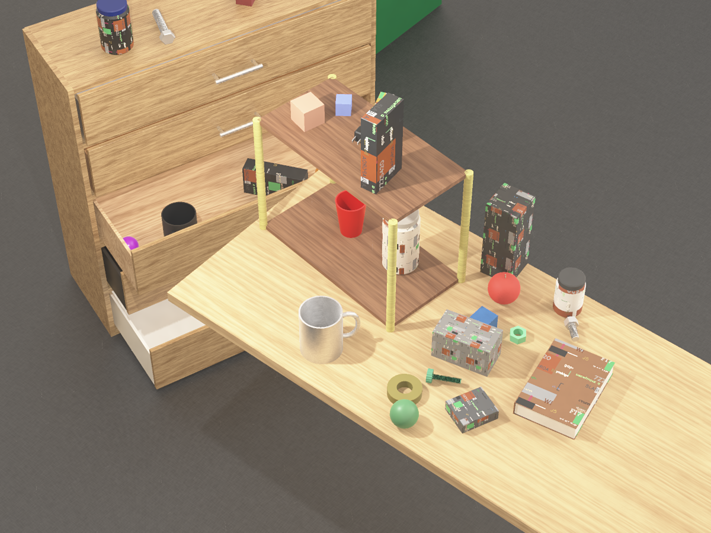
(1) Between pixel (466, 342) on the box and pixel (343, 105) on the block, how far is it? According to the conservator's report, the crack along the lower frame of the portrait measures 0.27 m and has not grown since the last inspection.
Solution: approx. 0.55 m
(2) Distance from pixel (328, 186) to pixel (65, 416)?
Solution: approx. 1 m
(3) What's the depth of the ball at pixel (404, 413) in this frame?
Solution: approx. 2.86 m
